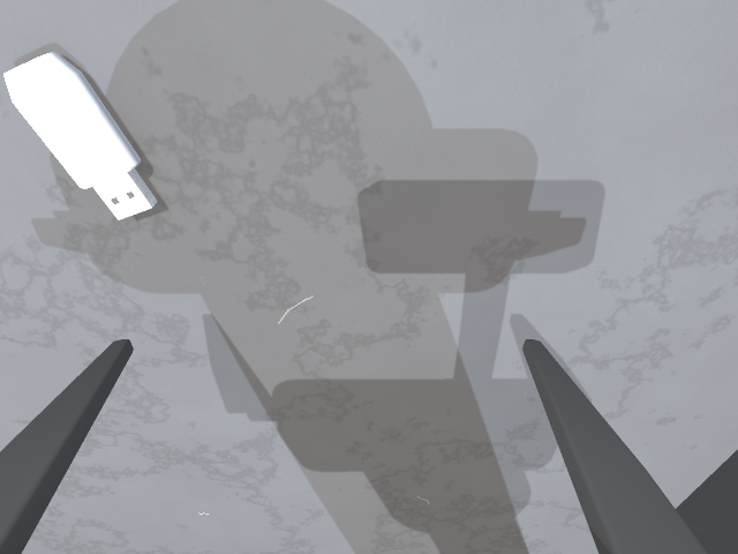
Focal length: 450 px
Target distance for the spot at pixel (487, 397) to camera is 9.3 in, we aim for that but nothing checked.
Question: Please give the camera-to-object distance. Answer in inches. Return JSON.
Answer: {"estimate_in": 7.6}

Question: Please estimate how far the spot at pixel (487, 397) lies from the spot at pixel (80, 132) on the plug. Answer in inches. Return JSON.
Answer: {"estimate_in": 6.7}

